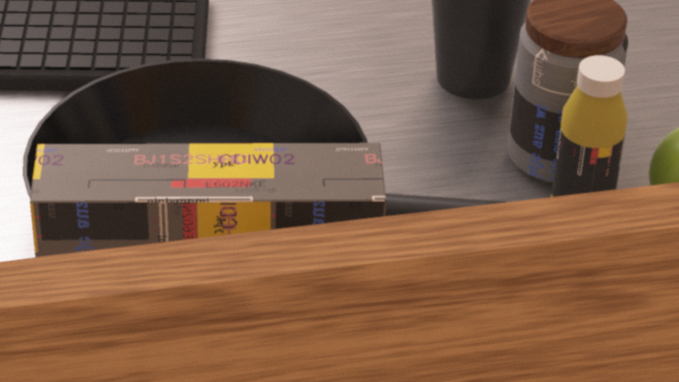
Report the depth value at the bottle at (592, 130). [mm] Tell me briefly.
Depth: 1213 millimetres.
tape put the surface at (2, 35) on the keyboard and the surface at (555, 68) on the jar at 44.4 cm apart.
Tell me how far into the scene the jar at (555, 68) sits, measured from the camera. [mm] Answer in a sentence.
It's 1242 millimetres away.
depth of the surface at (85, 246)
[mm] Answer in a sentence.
The camera is 1042 millimetres from the surface at (85, 246).
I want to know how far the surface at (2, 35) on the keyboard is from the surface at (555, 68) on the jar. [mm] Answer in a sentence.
It comes to 444 millimetres.
